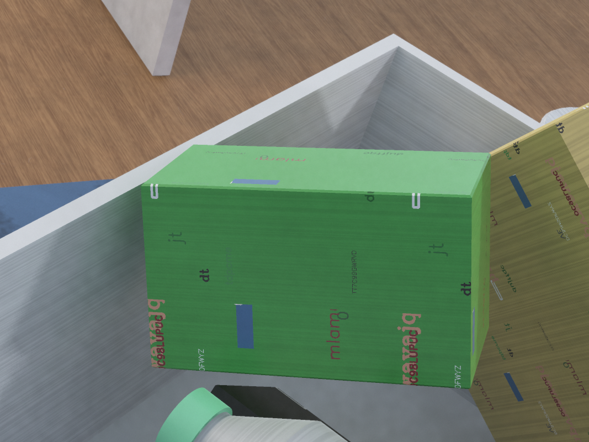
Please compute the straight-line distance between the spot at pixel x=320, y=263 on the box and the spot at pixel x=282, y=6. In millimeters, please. Somewhere around 2009 millimetres.
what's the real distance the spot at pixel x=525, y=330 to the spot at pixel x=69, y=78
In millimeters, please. About 1593 millimetres apart.
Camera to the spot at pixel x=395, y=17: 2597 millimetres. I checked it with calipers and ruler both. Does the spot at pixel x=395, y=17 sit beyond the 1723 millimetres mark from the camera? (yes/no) yes
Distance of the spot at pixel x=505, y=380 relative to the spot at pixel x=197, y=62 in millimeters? It comes to 1668 millimetres.
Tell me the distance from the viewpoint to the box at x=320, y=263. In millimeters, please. Depth: 538 millimetres.
